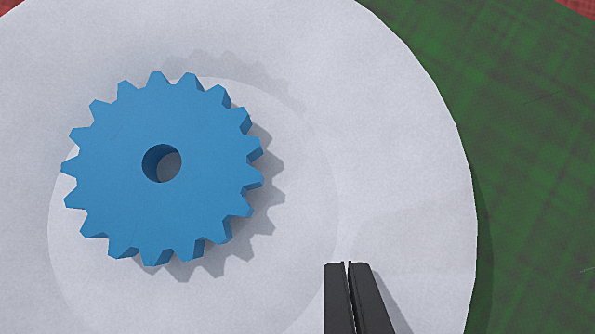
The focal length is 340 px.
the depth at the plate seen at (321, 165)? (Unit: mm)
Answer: 104
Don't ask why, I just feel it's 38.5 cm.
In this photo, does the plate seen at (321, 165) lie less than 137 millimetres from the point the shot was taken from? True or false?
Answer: true
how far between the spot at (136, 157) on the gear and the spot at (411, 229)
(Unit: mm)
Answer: 77
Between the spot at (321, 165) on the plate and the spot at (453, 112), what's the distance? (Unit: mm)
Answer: 47
